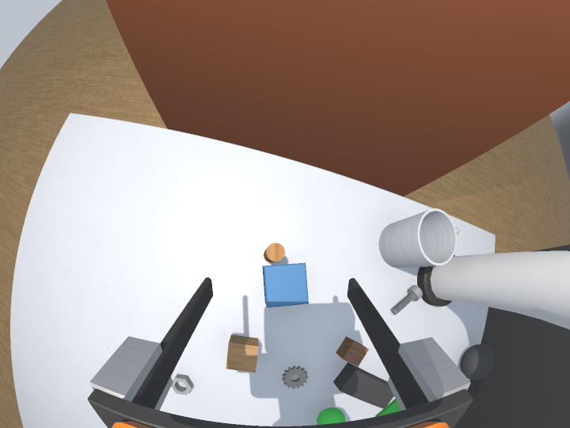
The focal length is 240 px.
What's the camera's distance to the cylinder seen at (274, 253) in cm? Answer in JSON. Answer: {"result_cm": 24.1}
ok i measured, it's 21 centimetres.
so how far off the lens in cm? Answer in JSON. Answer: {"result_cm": 21}
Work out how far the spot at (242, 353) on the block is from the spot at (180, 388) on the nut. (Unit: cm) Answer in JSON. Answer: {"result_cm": 10.2}
